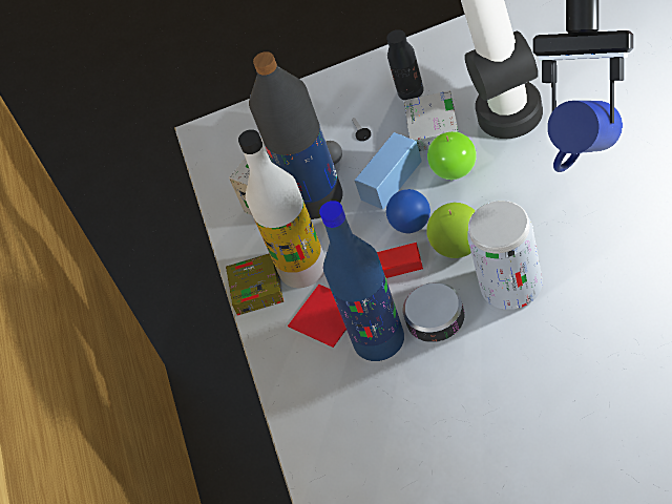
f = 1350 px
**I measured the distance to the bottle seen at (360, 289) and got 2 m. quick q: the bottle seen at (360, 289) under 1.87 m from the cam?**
Nope

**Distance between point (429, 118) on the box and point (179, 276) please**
1.08 m

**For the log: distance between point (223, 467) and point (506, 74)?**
1.15 m

